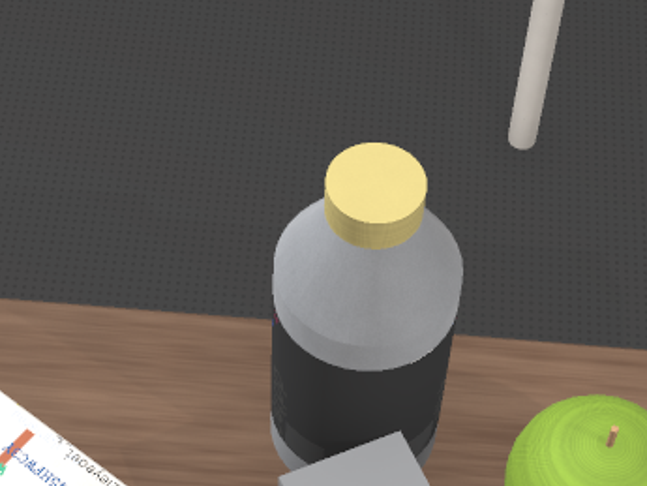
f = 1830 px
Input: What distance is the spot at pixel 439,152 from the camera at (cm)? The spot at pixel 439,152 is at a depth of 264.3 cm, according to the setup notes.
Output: 264.3 cm.
